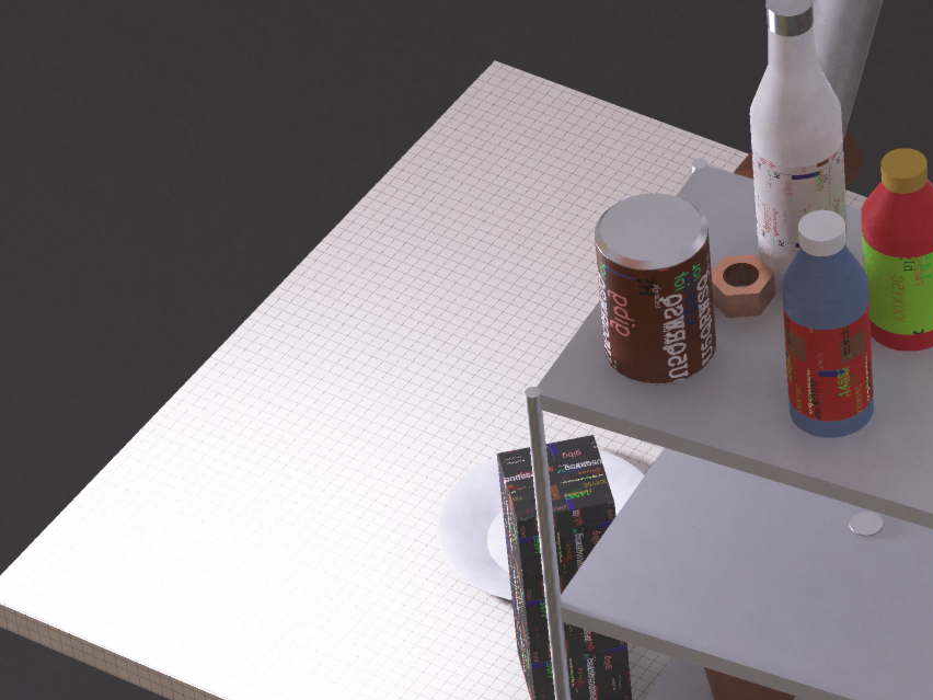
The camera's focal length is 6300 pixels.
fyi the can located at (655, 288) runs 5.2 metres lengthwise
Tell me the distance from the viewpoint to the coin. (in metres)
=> About 4.32 metres from the camera.
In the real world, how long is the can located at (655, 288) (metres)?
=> Roughly 0.13 metres. The 5.2 metres figure must have the wrong number or unit.
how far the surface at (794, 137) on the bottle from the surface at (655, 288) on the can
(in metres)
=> My estimate is 0.14 metres.
